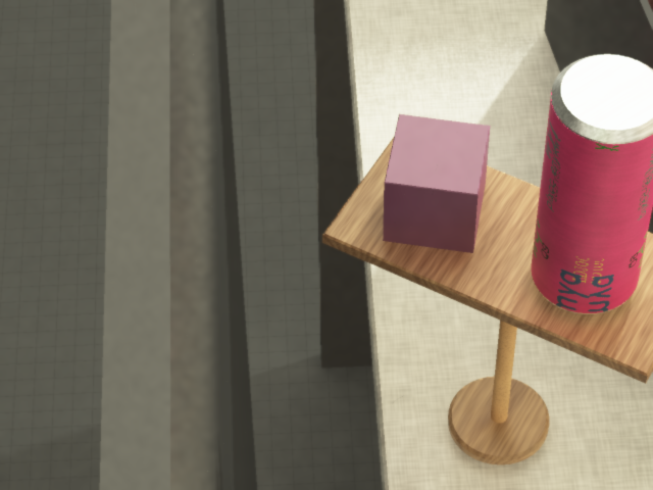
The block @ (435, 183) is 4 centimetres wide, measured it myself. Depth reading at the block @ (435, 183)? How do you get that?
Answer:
Actual size ~ 4.0 cm (your figure)
Opposite edges: (386, 176), (484, 189)
Size in pixels = sqrt((484 - 386)**2 + (189 - 176)**2) = 99 px
Focal length ~ 1990 px
Distance from the camera = focal length * actual size / size in pixels = 1990 * 4.0 / 99 = 80.4 cm
